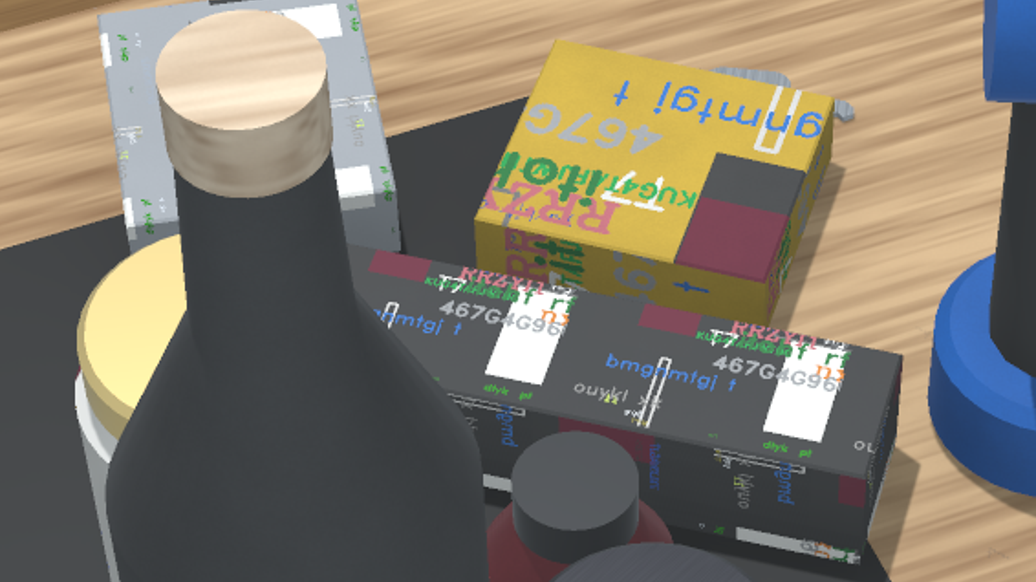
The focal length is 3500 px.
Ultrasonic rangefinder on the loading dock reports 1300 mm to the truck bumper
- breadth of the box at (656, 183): 88 mm
